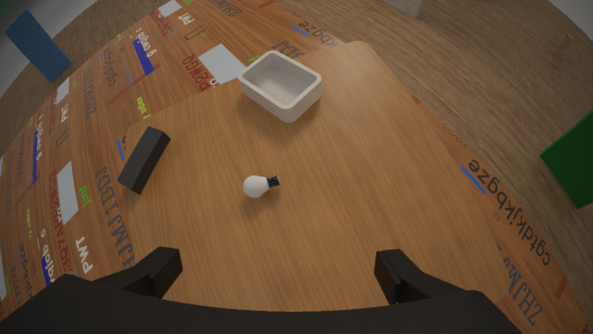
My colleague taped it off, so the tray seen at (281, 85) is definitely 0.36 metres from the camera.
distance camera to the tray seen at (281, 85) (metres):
0.36
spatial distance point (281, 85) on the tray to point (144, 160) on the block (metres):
0.224
